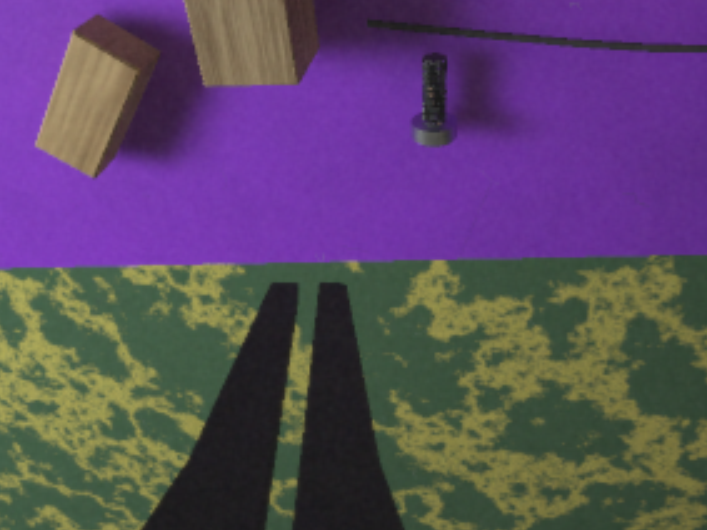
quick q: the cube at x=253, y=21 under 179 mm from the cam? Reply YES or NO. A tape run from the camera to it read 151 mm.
YES

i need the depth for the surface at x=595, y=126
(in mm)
183 mm

